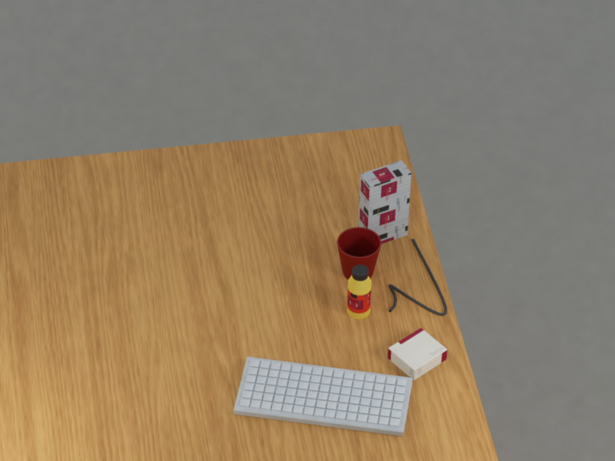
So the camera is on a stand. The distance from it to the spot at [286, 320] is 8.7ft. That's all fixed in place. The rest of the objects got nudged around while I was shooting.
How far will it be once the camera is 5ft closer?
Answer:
3.7ft
